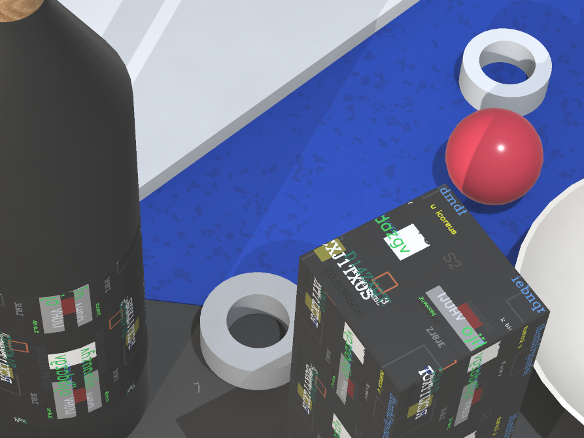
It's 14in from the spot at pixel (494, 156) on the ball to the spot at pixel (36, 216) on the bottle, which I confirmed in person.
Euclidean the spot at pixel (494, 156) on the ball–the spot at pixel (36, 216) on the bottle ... 14in
